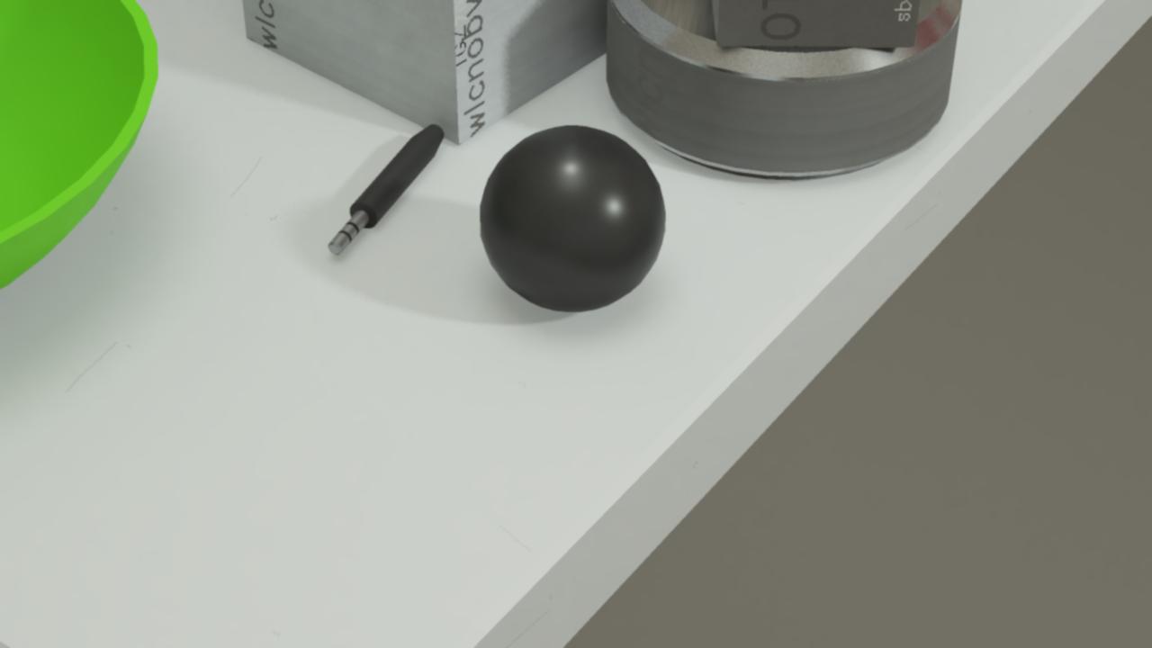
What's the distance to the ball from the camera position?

421 millimetres

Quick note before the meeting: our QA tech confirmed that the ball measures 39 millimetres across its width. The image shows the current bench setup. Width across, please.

39 millimetres

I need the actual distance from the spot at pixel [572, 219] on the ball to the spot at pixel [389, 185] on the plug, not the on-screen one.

68 millimetres

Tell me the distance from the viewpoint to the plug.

476 millimetres

